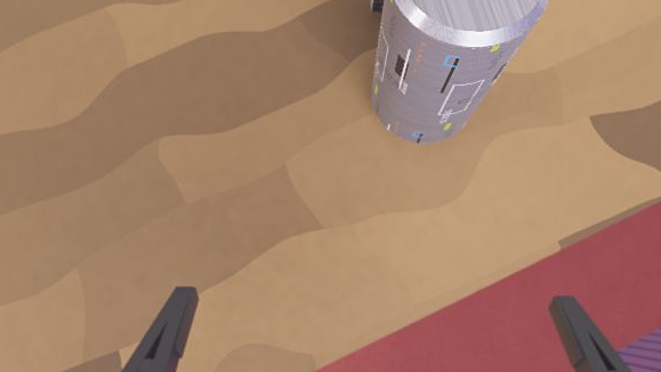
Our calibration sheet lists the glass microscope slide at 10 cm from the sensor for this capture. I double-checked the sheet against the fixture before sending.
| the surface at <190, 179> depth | 29 cm |
